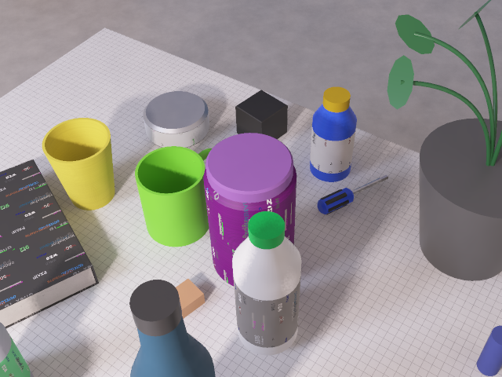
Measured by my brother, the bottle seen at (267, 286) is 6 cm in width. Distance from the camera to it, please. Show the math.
Physical size: about 6.0 cm (your figure)
Edge pixels: (234, 283), (300, 283)
Size in the image = 300 - 234 = 66 px
Focal length: about 620 px
Depth = focal length * physical size / size in the image = 620 * 6.0 / 66 = 56.4 cm
